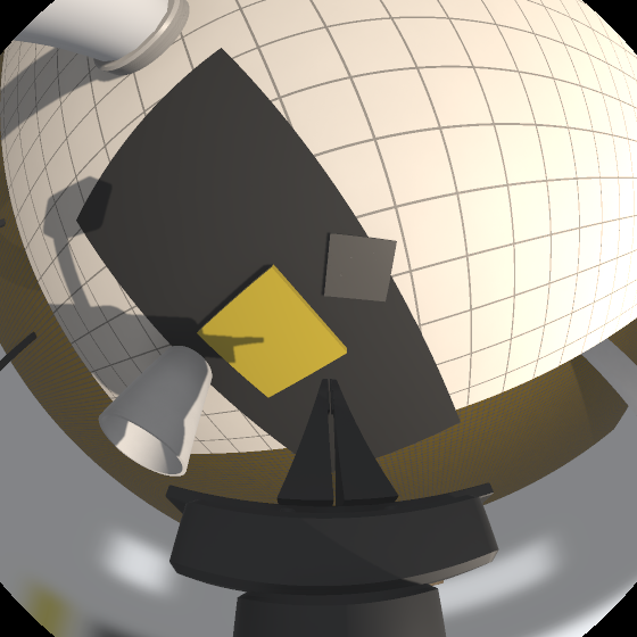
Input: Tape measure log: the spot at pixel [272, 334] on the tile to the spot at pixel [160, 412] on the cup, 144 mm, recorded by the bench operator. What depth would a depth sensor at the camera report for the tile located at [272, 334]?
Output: 277 mm
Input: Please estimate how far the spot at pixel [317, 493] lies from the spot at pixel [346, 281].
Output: 194 mm
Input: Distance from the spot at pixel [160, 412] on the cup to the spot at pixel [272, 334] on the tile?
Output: 144 mm
